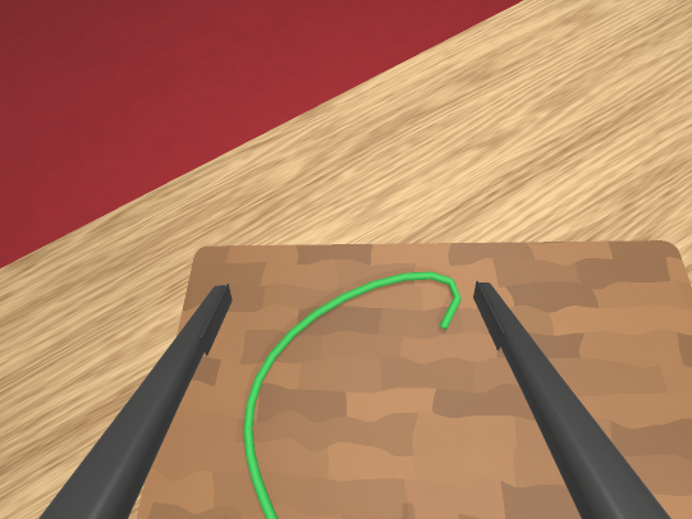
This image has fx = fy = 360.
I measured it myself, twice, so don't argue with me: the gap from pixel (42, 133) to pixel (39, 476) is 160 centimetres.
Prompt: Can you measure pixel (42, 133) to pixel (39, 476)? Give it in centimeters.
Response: 160

